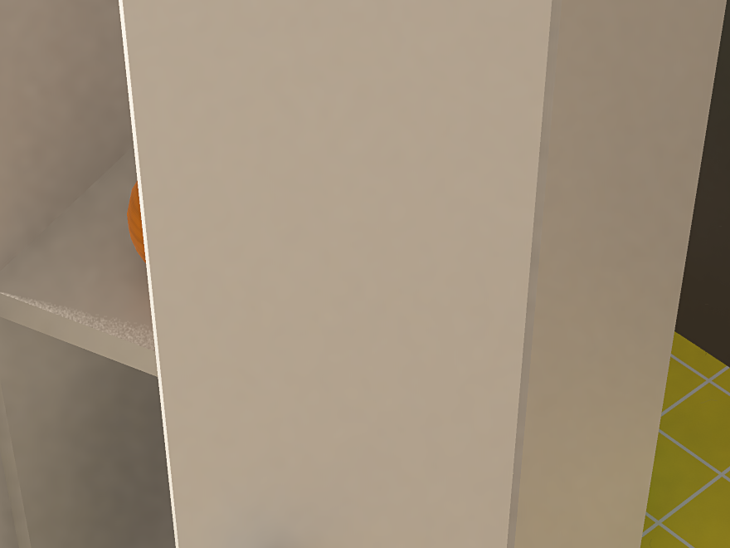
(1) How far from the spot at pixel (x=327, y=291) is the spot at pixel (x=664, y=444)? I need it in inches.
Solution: Approximately 22.7 inches
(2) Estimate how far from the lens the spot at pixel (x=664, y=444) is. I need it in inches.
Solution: Approximately 42.4 inches
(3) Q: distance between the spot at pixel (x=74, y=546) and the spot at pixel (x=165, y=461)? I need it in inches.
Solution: Approximately 3.4 inches
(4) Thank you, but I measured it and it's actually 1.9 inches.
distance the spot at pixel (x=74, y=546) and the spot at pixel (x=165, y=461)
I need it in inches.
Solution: 1.9 inches
